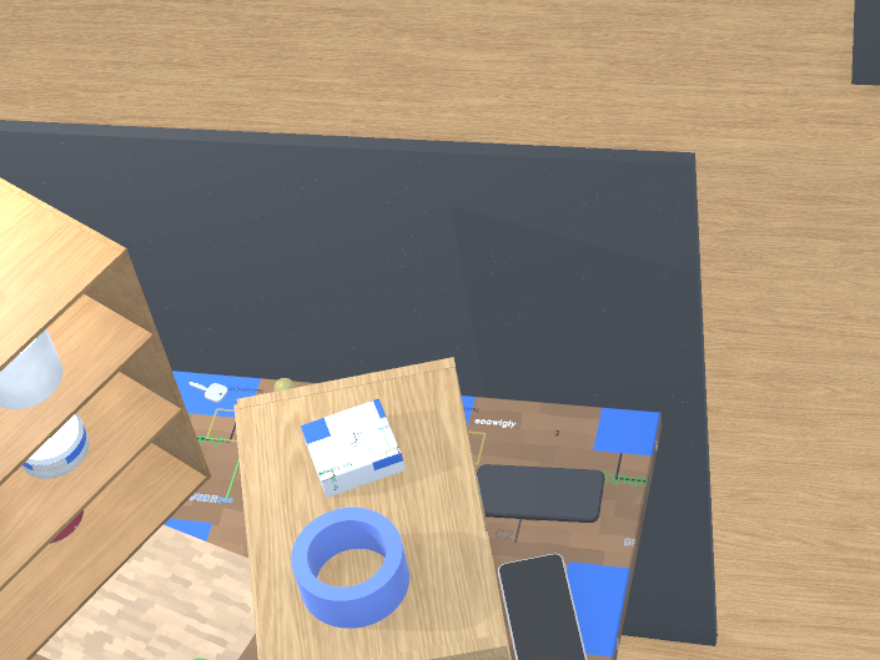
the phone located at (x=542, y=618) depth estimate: 2.25 m
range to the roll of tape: 1.96 m
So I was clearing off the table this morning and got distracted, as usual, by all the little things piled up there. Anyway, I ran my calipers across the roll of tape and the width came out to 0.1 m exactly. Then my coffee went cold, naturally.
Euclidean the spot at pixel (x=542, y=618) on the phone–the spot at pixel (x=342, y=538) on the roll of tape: 0.37 m
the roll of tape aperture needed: 0.1 m
